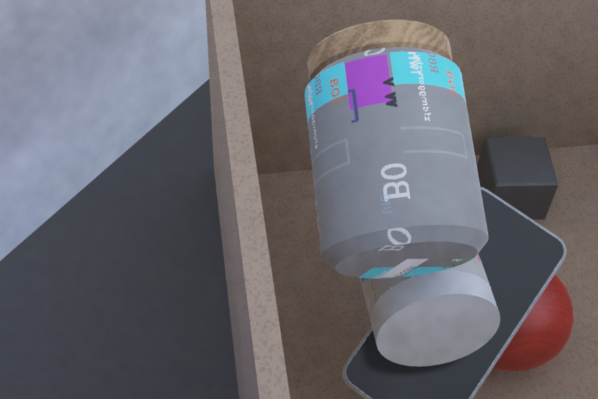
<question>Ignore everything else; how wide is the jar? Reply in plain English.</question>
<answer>Roughly 7.7 cm.</answer>
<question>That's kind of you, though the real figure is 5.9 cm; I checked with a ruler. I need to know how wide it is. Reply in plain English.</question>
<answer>5.9 cm wide.</answer>
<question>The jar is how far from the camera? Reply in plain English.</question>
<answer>34 cm from the camera.</answer>
